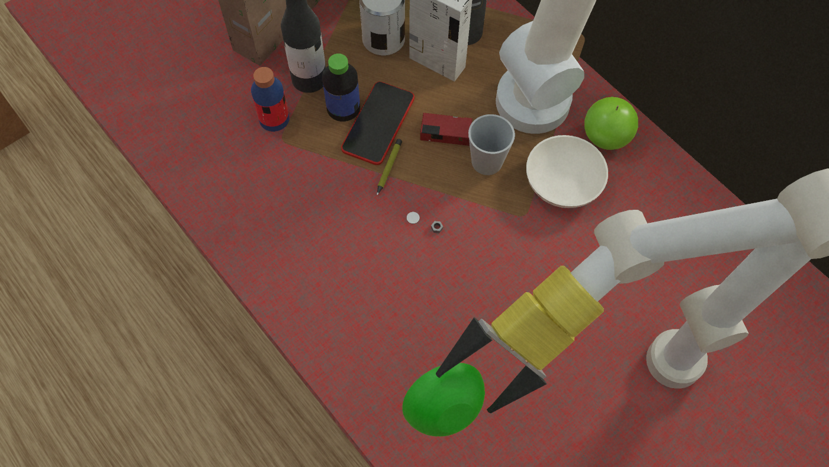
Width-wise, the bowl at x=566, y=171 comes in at 0.4 feet.
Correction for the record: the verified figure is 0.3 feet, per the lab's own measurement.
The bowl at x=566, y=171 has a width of 0.3 feet.
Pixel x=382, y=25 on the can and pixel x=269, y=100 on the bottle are 0.5 feet apart.
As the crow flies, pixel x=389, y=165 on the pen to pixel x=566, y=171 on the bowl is 0.7 feet.
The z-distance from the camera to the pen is 3.2 feet.
